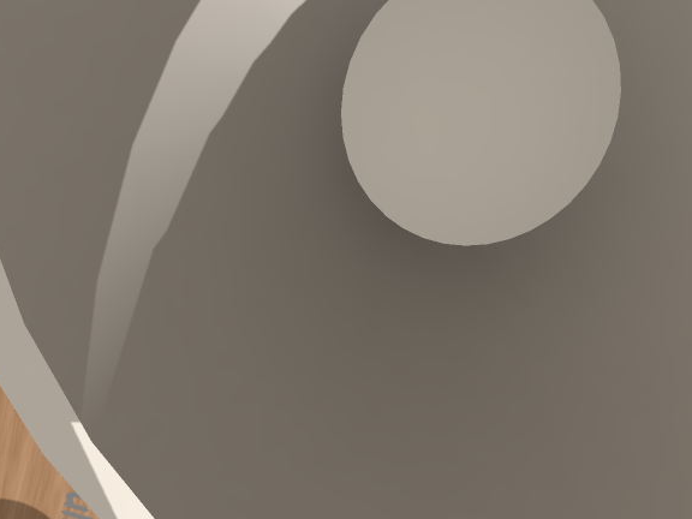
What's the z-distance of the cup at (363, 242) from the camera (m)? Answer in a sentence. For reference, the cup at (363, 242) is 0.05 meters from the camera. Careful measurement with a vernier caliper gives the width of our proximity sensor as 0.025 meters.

Seen from the camera, the cup at (363, 242) lies at a depth of 0.05 meters.

